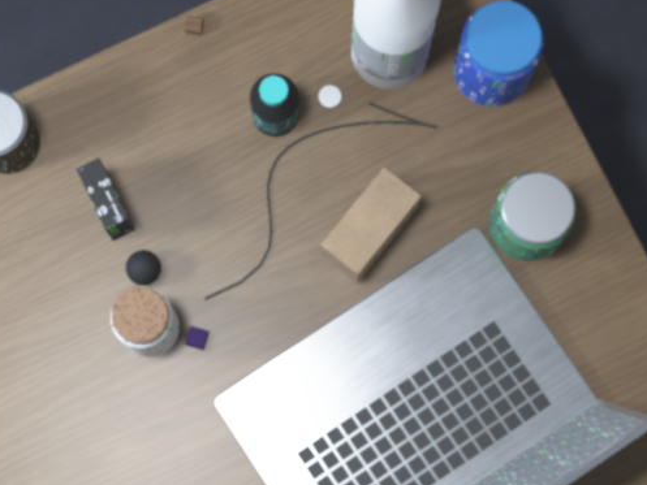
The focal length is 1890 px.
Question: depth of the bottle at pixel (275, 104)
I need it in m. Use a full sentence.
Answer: The bottle at pixel (275, 104) sits 2 m from the camera.

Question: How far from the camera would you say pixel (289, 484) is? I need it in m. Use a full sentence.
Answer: The depth of pixel (289, 484) is 2.1 m.

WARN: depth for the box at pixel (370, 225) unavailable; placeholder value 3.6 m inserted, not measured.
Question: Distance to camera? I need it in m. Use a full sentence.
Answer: The box at pixel (370, 225) has a depth from the camera of 2.1 m.

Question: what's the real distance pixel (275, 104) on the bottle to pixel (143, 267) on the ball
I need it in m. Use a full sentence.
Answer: The vector from pixel (275, 104) on the bottle to pixel (143, 267) on the ball has a length of 0.2 m.

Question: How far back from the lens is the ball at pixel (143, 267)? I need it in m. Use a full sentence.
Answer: The distance between the lens and the ball at pixel (143, 267) is 2.1 m.

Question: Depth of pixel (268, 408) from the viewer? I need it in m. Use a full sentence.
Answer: Pixel (268, 408) has a depth from the camera of 2.1 m.

